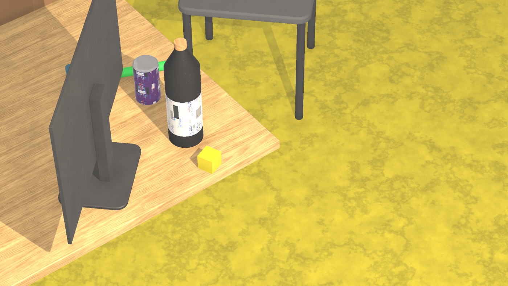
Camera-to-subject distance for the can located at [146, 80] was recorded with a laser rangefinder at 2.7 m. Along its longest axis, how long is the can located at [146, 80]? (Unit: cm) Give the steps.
Depth = 270.0 cm (your figure)
Endpoints: (144, 54), (148, 104)
Apparent size = √((148 − 144)² + (104 − 54)²) = 50 px
Focal length ≈ 1290 px
Real size = depth × apparent size / focal length = 270.0 × 50 / 1290 = 10.5 cm
